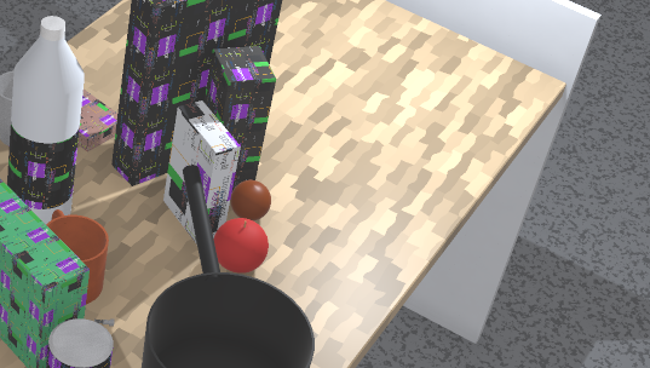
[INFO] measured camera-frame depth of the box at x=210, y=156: 1.9 metres.
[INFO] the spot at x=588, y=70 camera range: 3.61 metres.
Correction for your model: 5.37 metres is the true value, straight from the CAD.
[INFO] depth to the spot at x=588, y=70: 5.37 metres.
